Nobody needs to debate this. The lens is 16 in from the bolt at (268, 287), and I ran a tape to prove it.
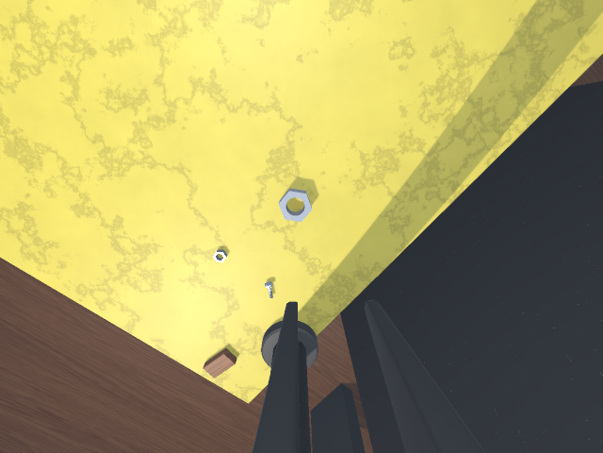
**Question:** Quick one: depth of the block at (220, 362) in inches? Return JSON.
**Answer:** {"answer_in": 17.5}

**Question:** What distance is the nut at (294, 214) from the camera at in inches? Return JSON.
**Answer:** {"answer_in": 14.5}

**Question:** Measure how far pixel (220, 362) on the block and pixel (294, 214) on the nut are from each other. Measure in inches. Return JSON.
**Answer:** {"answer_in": 10.9}

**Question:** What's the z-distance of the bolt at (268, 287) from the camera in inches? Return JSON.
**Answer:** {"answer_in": 16}

